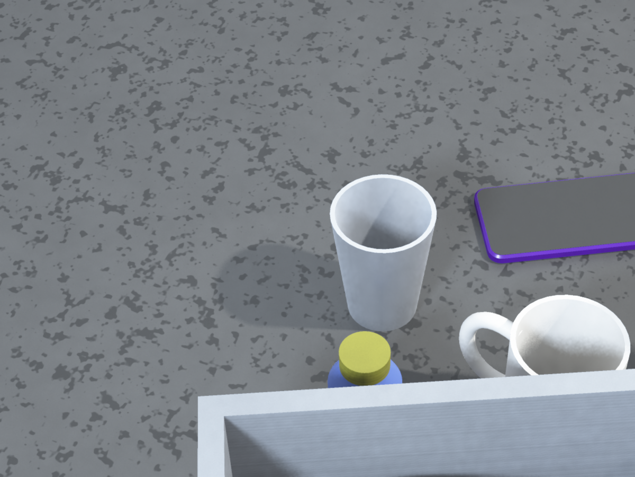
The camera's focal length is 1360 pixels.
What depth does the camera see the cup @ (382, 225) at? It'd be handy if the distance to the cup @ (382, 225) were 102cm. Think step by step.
Real size ≈ 10.5 cm
Edges: (375, 175), (404, 324)
Size in pixels = √((404 - 375)² + (324 - 175)²) = 152 px
Distance from the camera = focal length × real size / size in pixels = 1360 × 10.5 / 152 = 93.9 cm
